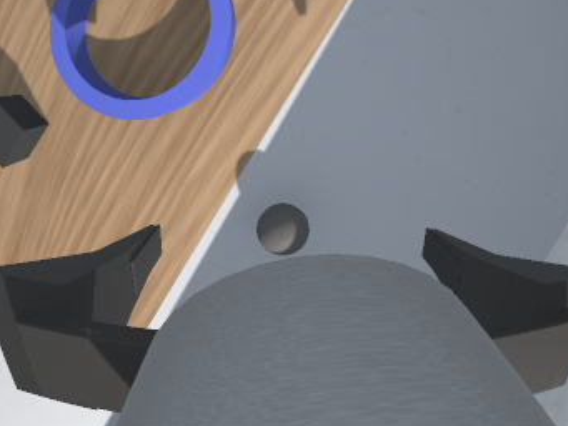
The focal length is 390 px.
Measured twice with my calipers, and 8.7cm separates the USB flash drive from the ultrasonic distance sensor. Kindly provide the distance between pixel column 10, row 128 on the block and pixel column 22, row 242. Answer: 8.8cm.
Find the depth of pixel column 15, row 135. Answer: 16.9cm.
